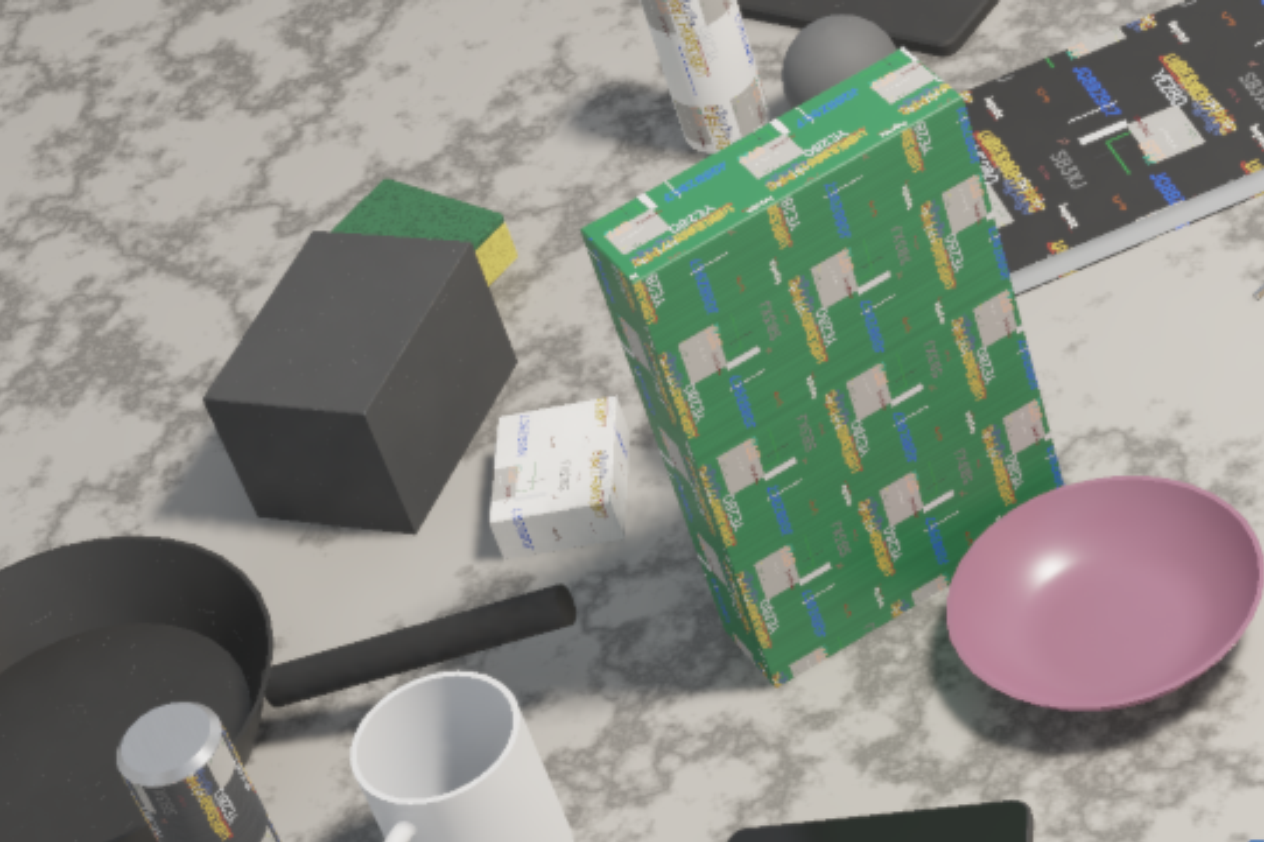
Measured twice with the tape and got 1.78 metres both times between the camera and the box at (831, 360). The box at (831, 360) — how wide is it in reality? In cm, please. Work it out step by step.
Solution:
Depth = 178.0 cm (given)
Edges: (654, 435), (1015, 304)
Apparent size = sqrt((1015 - 654)^2 + (435 - 304)^2) = 384 px
Focal length: about 3670 px
Actual size = depth * apparent size / focal length = 178.0 * 384 / 3670 = 18.6 cm
